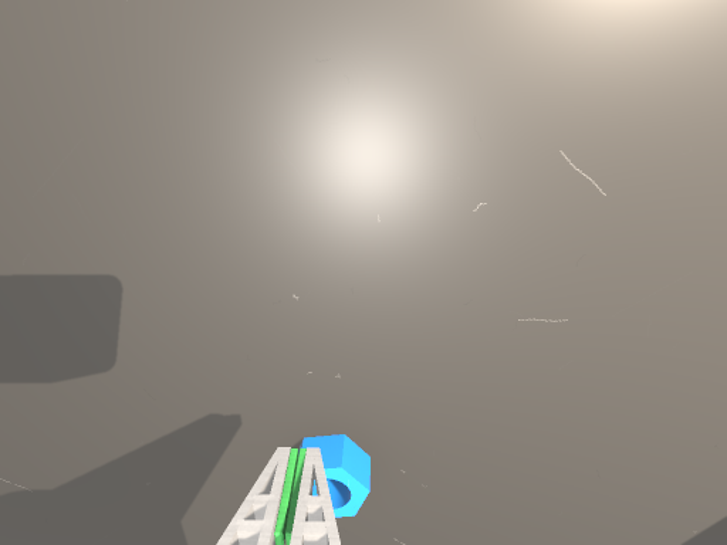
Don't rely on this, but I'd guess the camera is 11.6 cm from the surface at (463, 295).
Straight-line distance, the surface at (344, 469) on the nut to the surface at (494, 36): 19.3 cm.
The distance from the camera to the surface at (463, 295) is 17.5 cm.
